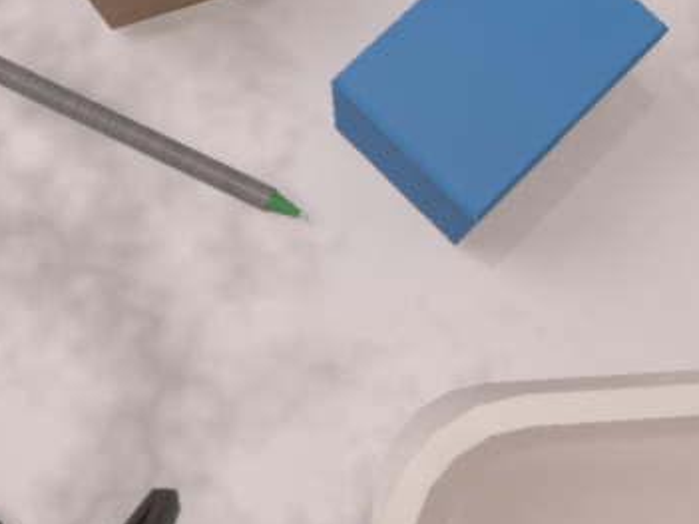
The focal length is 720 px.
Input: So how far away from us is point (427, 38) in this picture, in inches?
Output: Around 6.3 in.
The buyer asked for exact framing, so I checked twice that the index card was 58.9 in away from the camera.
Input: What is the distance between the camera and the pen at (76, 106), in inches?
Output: Maybe 7.6 in.
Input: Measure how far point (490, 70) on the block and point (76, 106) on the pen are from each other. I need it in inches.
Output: Straight line: 4.3 in.
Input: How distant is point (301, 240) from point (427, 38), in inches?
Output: It comes to 2.5 in.
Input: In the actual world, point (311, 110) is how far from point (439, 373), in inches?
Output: I'd say 3.2 in.
